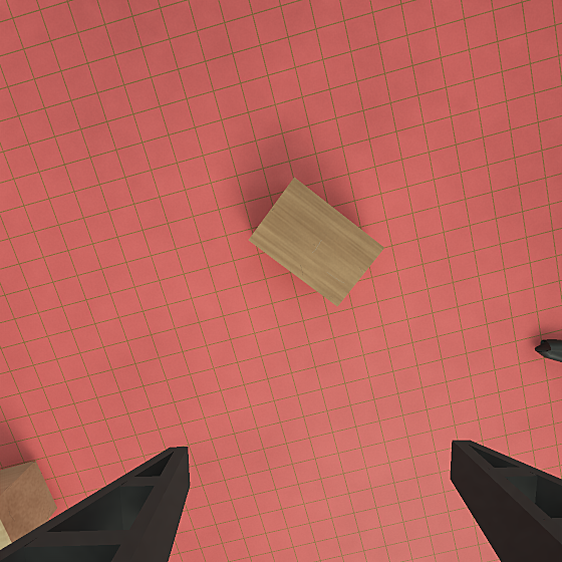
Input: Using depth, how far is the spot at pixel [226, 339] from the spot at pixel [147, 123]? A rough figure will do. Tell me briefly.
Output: The distance is about 10 cm.
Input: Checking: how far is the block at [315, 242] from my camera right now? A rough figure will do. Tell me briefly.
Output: 13 cm.
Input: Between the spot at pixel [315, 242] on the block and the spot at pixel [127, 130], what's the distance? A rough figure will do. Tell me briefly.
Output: Roughly 9 cm.
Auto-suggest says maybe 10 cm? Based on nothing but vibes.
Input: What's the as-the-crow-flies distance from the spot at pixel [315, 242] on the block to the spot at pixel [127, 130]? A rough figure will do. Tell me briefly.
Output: That's roughly 9 cm.
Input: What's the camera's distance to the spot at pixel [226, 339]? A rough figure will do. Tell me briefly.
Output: Its depth is about 16 cm.
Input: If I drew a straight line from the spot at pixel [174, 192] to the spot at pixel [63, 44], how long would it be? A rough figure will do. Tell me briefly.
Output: roughly 7 cm
